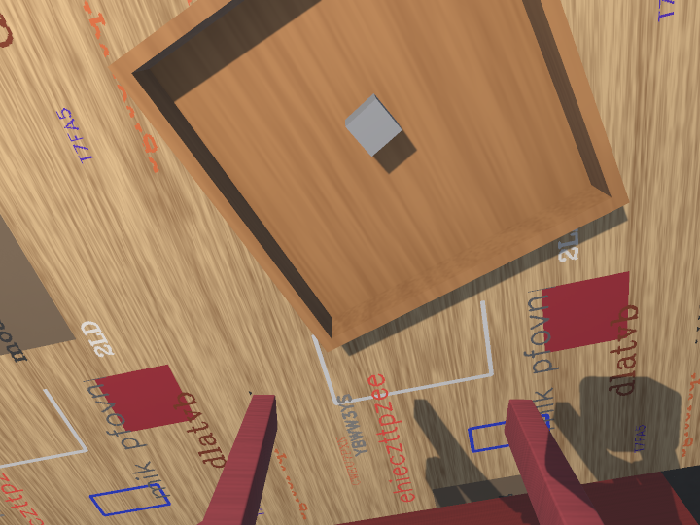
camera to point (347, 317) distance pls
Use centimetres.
25.7
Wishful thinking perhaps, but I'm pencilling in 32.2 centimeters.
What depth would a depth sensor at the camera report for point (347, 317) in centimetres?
25.7
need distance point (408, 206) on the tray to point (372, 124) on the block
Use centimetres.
5.1
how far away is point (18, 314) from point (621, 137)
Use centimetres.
32.9
